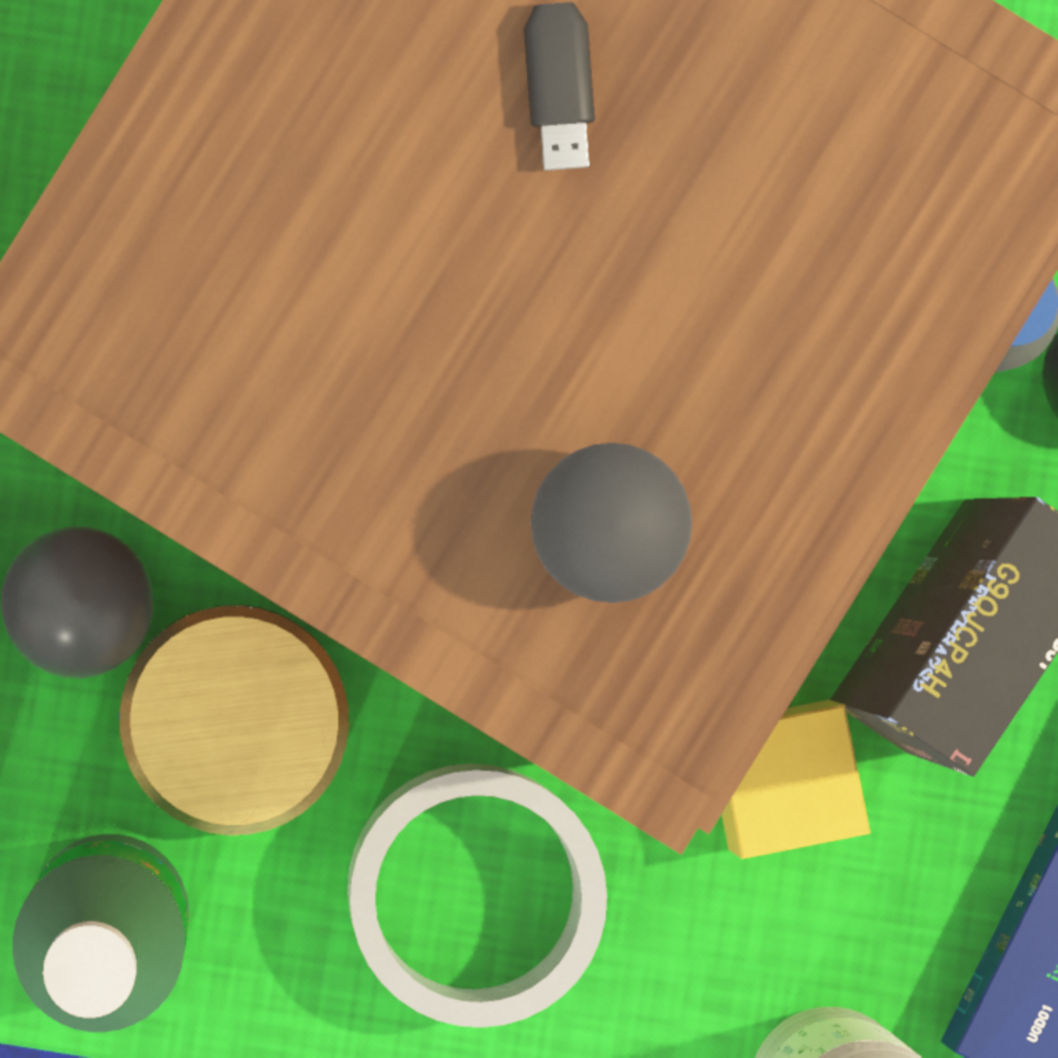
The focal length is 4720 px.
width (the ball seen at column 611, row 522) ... 4 centimetres
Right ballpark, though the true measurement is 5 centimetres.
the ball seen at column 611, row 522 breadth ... 5 centimetres
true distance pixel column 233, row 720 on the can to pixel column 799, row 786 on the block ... 25 centimetres
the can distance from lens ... 208 centimetres
